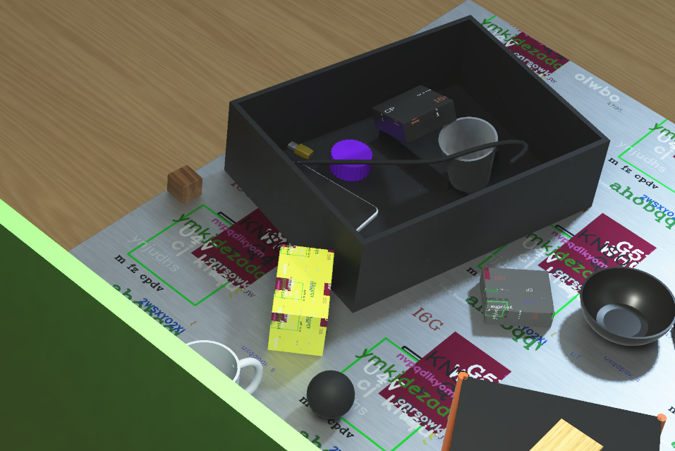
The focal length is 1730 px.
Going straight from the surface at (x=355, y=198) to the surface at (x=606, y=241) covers 34 cm.
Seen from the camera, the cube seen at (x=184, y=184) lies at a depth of 225 cm.
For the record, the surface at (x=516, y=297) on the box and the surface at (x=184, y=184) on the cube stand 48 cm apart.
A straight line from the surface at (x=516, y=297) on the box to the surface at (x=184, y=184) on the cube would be 48 cm long.
